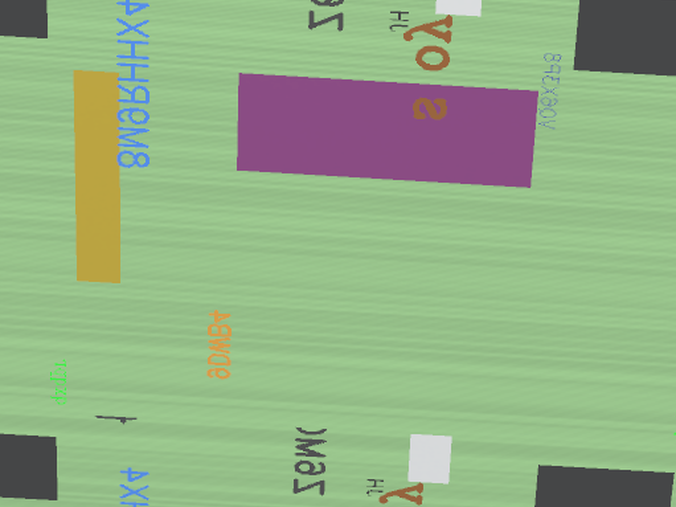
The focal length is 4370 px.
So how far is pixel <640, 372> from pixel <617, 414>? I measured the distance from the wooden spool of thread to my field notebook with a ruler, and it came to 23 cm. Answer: 0.9 cm.
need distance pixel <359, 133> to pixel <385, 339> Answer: 3.8 cm.
